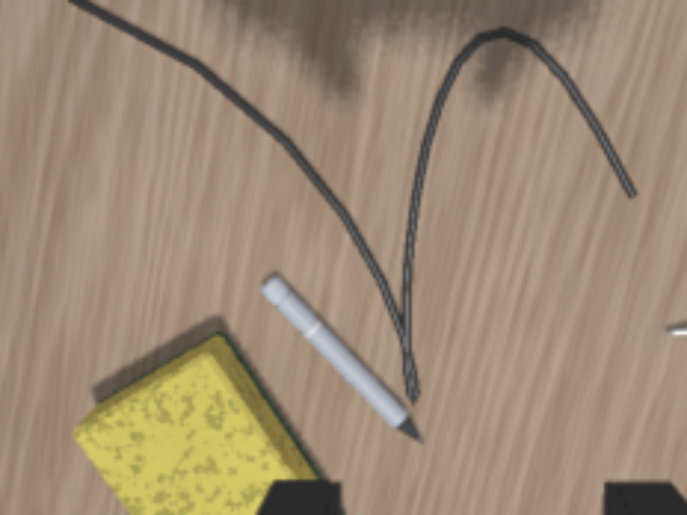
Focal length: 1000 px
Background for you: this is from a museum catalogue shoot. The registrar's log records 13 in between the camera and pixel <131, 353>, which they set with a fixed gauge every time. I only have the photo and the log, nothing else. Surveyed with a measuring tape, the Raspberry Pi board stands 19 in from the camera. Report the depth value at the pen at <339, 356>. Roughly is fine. 13 in
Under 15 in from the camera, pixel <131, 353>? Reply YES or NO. YES
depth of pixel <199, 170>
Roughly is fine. 13 in
